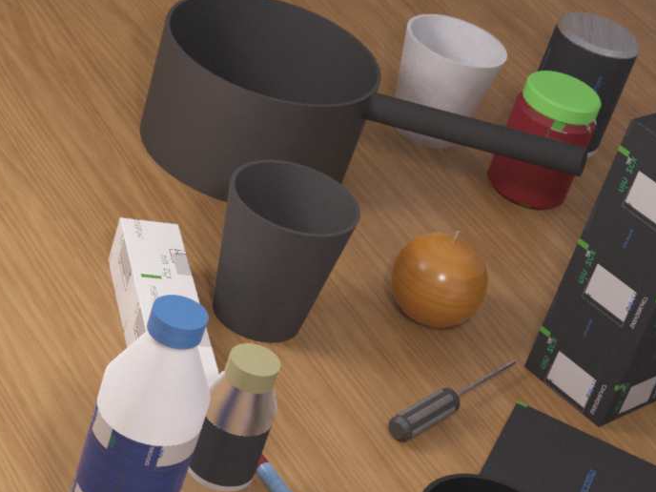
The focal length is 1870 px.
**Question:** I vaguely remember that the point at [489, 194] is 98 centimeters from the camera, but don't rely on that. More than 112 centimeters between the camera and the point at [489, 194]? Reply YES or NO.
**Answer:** YES.

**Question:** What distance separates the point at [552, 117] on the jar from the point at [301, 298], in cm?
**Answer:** 34 centimeters.

